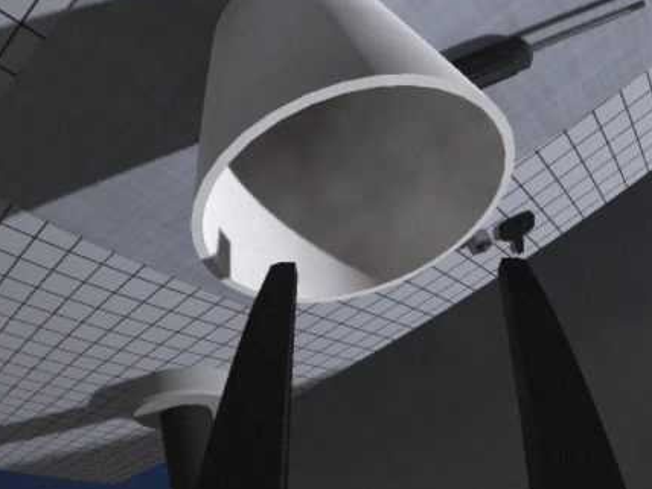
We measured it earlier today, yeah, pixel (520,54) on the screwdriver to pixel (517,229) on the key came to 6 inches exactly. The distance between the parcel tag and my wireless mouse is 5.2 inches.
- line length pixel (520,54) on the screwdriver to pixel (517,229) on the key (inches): 6
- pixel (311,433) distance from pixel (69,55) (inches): 25
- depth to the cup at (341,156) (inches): 7
